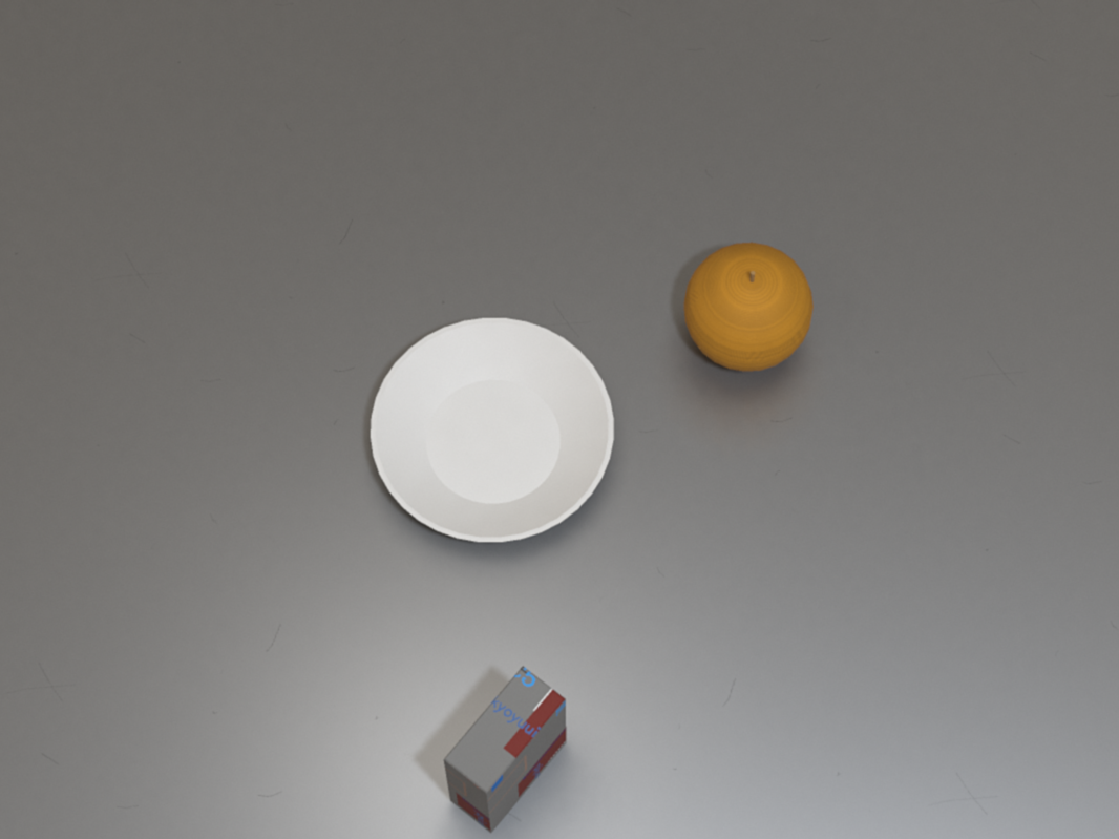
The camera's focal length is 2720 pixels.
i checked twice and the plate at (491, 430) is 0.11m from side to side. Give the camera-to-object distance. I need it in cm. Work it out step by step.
Actual size = 11.0 cm (from the question)
Edges: (371, 430), (613, 430)
Apparent size = 613 - 371 = 242 px
Depth = focal length · actual size / apparent size = 2720 · 11.0 / 242 = 123.6 cm
